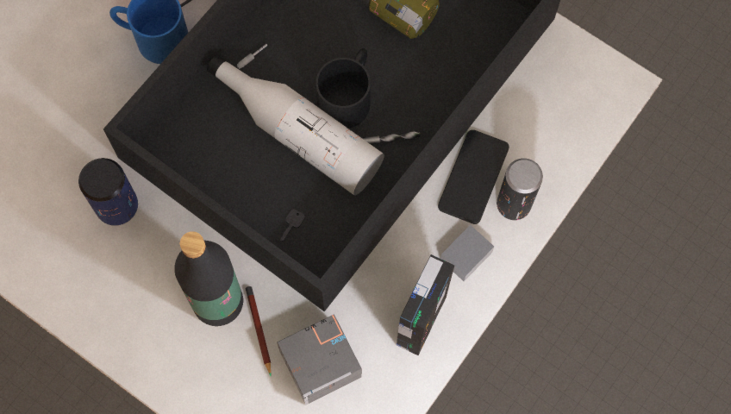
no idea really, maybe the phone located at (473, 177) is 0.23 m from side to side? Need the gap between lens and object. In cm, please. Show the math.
Real size ≈ 6.7 cm
Edge pixels: (453, 168), (494, 184)
Size in pixels = √((494 - 453)² + (184 - 168)²) = 44 px
Focal length ≈ 1260 px
Depth = focal length × real size / size in pixels = 1260 × 6.7 / 44 = 191.9 cm
